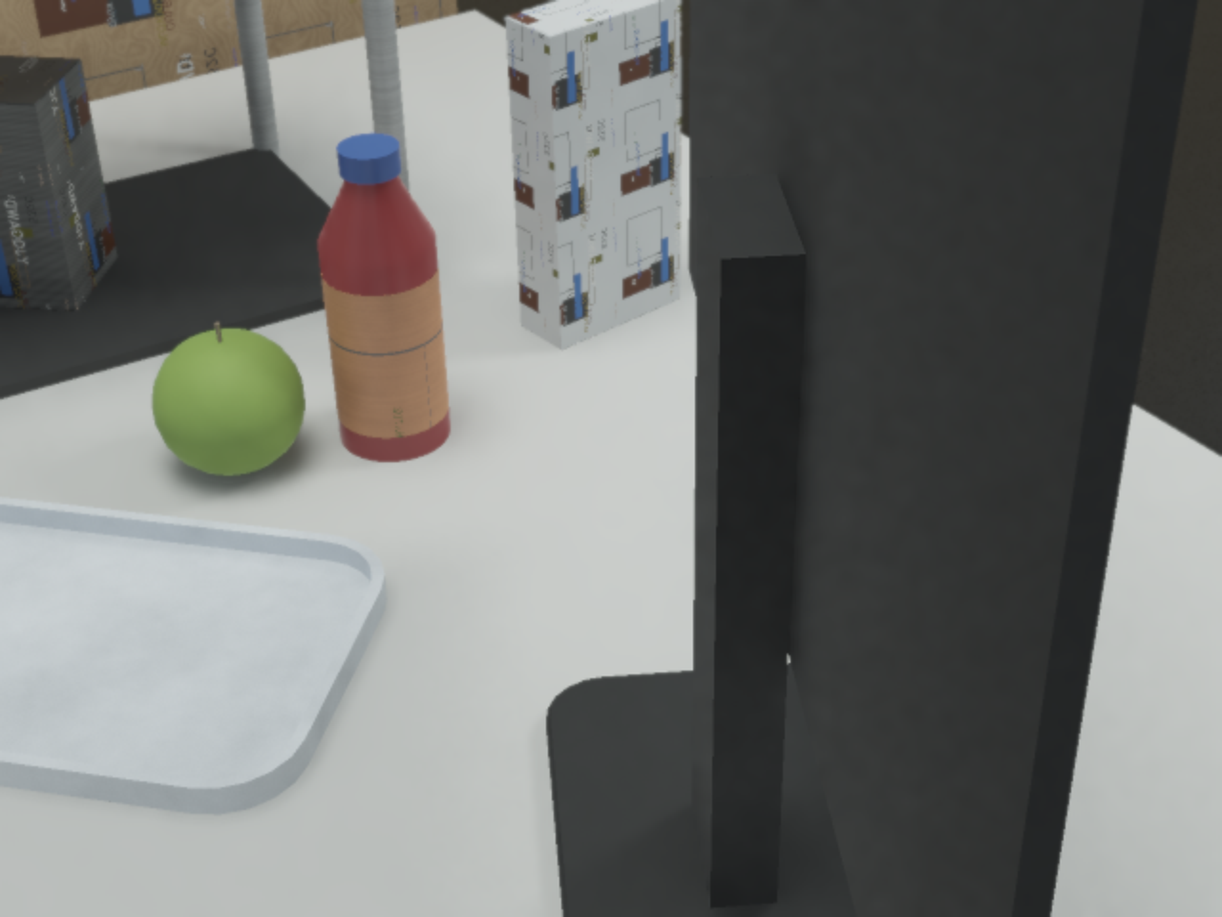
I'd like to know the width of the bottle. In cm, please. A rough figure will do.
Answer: Close to 6cm.
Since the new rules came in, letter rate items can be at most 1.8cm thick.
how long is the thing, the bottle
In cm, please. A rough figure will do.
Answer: 17cm.
